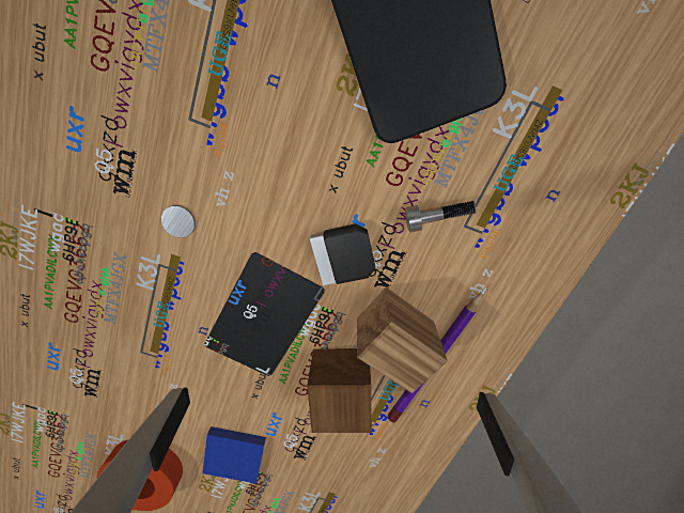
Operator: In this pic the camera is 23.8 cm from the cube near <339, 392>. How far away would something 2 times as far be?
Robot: 47.6 cm
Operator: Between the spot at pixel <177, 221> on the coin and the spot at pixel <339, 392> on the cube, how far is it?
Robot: approximately 14.7 cm
